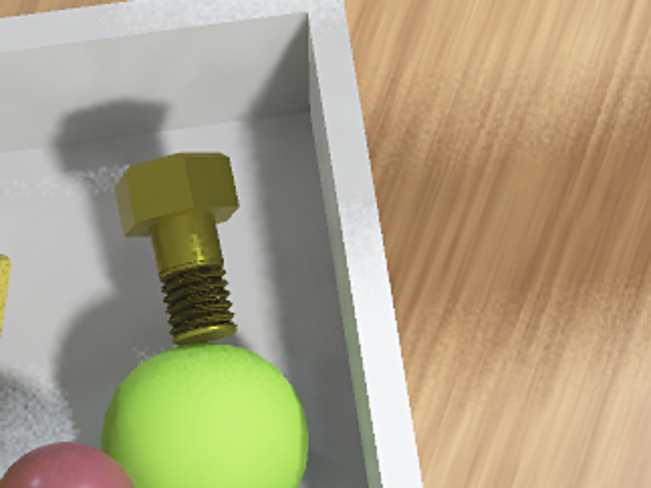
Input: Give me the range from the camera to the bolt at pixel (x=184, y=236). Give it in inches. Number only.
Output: 34.2
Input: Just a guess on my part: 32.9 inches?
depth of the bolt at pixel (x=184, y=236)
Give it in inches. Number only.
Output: 34.2
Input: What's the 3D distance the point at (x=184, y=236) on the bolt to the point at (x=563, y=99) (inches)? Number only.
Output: 5.9
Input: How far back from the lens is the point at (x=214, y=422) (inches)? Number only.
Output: 33.5
